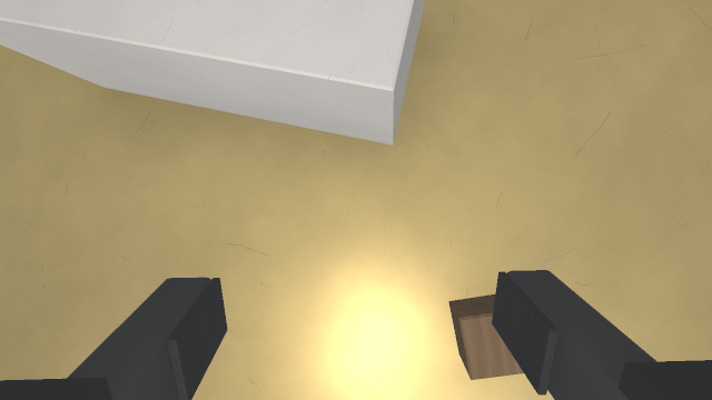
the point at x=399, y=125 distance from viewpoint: 18.3 cm.
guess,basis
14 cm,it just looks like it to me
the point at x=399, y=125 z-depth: 18.3 cm.
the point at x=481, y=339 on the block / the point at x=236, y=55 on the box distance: 15.1 cm.
